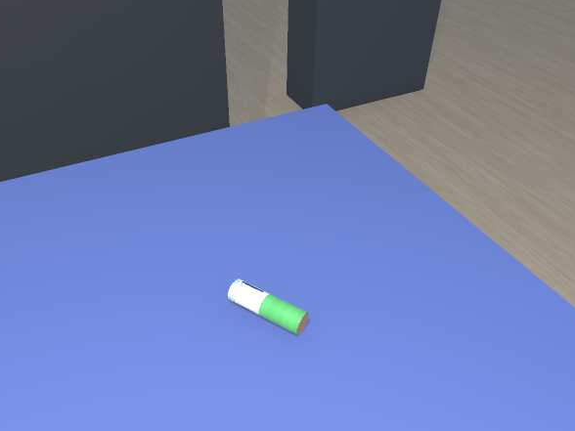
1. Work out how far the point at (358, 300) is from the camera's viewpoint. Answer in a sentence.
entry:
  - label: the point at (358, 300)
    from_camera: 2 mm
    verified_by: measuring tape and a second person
That 2 mm doesn't fit this picture. I'd estimate 333 mm.
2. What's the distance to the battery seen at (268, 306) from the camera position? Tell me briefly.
Depth: 311 mm.
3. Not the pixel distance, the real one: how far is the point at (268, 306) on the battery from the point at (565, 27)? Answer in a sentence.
It comes to 2713 mm.
